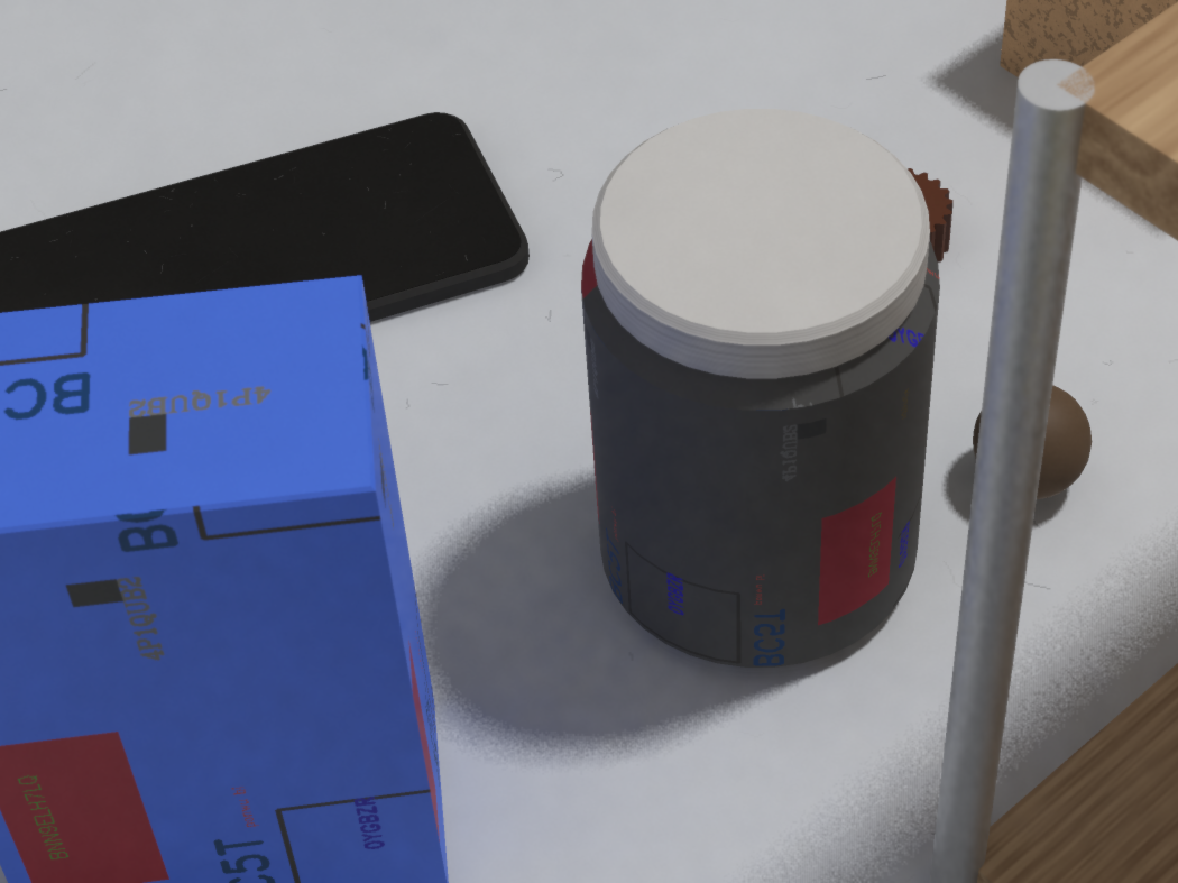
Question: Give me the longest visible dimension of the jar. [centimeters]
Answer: 14.3 centimetres

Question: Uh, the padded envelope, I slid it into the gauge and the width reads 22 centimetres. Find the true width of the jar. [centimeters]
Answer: 8.2 centimetres

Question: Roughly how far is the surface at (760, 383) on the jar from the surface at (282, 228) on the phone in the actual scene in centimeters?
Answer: 23.5 centimetres

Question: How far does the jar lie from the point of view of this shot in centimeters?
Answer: 55.1 centimetres

